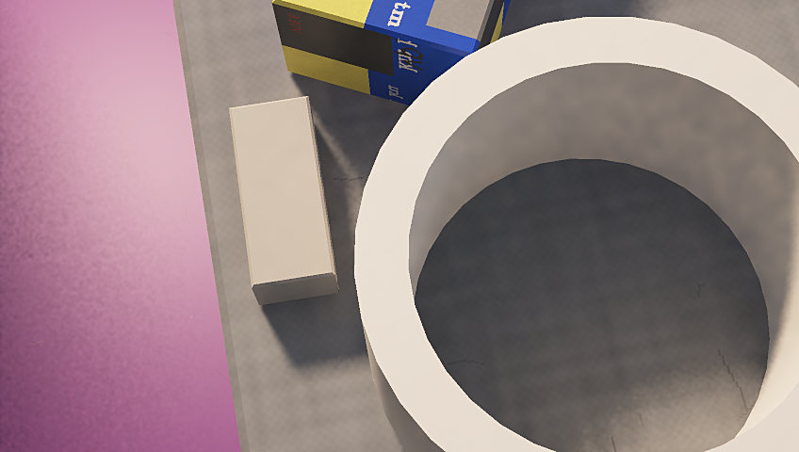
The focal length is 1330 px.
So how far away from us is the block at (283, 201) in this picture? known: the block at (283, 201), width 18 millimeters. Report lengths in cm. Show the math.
Physical size = 1.8 cm, as given
Endpoints: (241, 206), (324, 194)
Apparent size = sqrt((324 - 241)^2 + (206 - 194)^2) = 84 px
Distance = focal length * physical size / apparent size = 1330 * 1.8 / 84 = 28.5 cm
